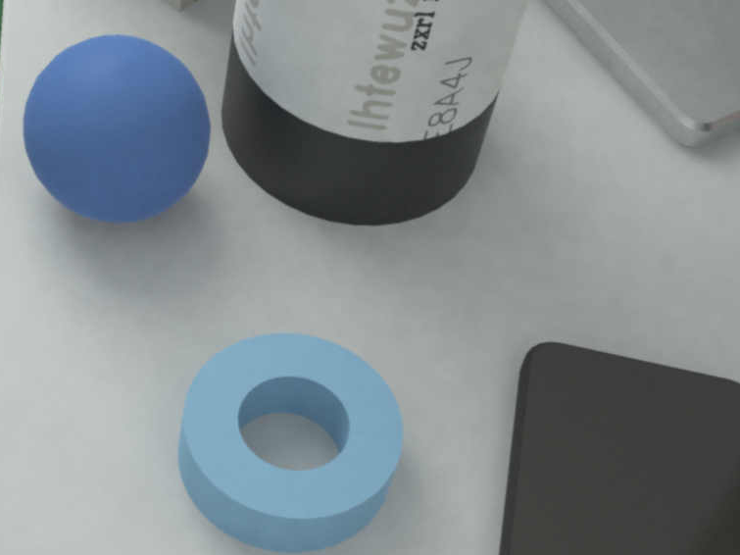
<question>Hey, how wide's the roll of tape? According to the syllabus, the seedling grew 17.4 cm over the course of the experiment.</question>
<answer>6.2 cm</answer>
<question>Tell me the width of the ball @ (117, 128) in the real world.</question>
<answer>5.5 cm</answer>
